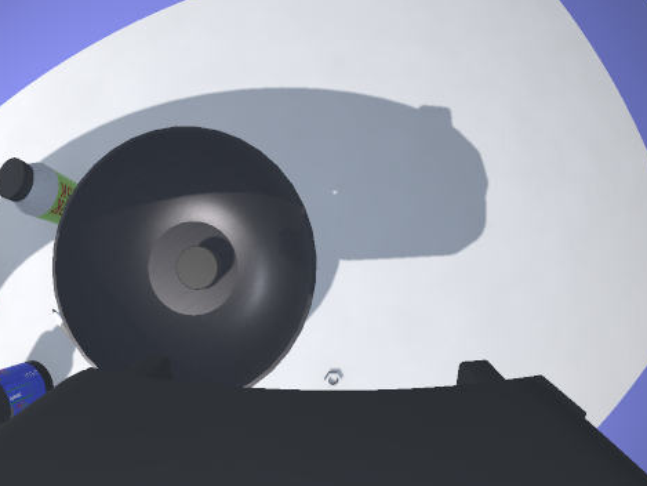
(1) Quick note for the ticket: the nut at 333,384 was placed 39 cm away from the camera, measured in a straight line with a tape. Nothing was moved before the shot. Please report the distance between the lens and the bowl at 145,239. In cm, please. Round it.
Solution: 37 cm
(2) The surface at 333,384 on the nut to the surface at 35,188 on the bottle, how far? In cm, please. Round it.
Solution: 38 cm
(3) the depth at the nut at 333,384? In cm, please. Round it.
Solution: 39 cm
